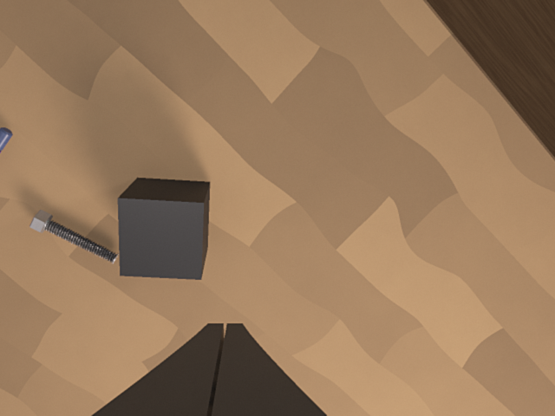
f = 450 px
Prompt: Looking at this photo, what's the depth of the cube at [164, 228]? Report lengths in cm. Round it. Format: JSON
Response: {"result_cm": 24}

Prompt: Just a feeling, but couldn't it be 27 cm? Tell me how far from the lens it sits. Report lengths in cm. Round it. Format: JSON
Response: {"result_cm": 24}

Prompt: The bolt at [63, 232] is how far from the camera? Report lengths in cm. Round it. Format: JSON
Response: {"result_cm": 27}

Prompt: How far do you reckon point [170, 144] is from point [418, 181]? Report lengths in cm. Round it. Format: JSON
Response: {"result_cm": 16}

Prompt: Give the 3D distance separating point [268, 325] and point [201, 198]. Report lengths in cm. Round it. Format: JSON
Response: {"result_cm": 12}

